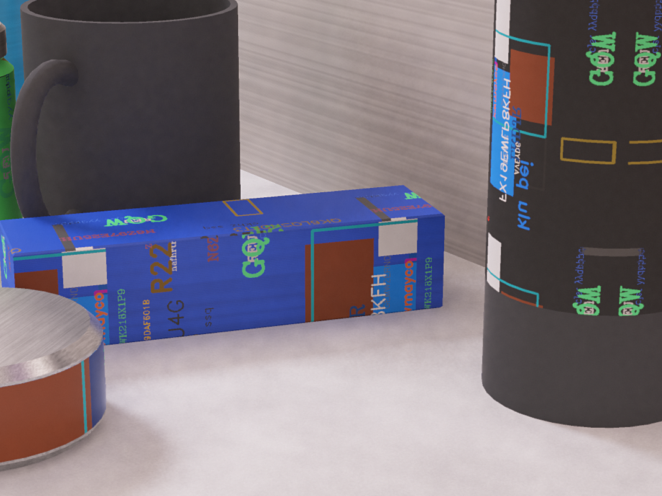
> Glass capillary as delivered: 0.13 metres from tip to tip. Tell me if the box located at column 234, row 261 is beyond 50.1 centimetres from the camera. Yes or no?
Yes
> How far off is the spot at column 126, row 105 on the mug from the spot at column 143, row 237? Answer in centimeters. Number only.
6.9
